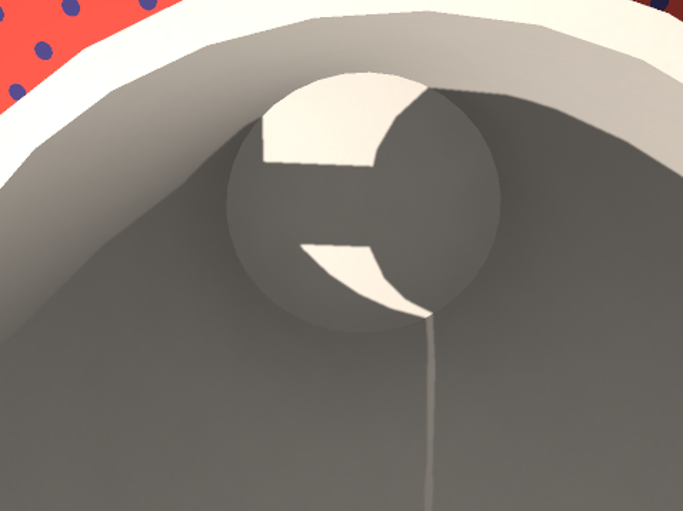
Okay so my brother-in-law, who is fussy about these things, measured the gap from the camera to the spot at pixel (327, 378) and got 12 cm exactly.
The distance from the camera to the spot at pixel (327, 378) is 12 cm.
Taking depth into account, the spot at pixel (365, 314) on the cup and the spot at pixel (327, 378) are 1.8 cm apart.
